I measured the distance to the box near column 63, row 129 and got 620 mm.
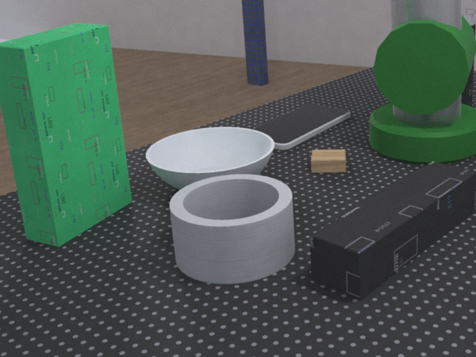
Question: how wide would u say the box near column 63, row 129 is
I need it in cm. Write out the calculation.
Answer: Depth ≈ 62.0 cm (from the question)
Endpoints: (8, 146), (121, 124)
Span in pixels = √((121 - 8)² + (146 - 124)²) = 115 px
Focal length ≈ 690 px
True span = depth × span in pixels / focal length = 62.0 × 115 / 690 = 10.3 cm
